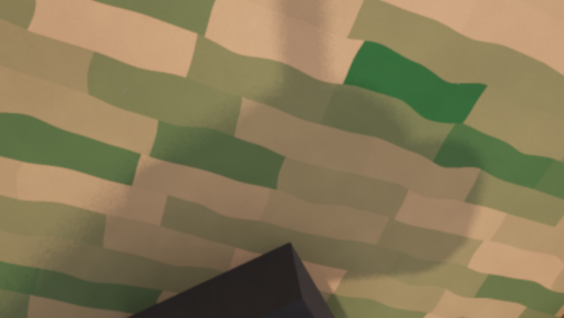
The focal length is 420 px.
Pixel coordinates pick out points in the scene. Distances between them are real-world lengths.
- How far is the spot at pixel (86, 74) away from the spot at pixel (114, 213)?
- 5.2 centimeters
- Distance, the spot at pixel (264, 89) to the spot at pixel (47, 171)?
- 8.2 centimeters
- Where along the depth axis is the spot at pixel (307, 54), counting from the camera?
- 14.3 centimeters
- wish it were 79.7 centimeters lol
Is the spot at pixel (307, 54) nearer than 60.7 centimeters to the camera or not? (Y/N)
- Y
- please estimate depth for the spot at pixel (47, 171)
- 15 centimeters
